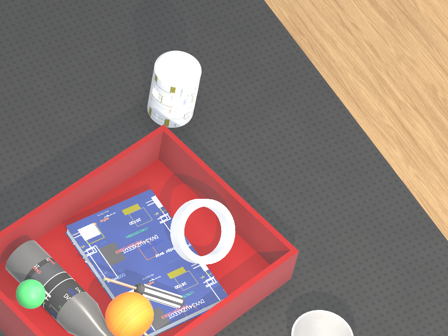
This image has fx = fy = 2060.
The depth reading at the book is 3.09 m.
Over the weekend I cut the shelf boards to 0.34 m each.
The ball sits 2.95 m from the camera.
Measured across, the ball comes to 0.04 m.
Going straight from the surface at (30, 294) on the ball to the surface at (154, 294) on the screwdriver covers 0.18 m.
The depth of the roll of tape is 3.1 m.
